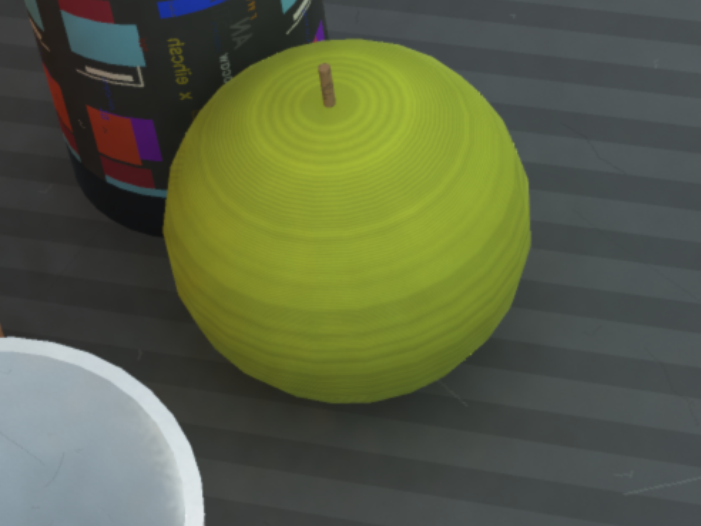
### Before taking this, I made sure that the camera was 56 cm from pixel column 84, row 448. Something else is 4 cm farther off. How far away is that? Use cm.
60 cm

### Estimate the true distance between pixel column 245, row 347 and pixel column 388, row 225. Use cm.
6 cm

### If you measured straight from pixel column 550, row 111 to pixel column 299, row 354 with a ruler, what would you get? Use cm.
17 cm

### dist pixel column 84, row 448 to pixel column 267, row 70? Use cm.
15 cm

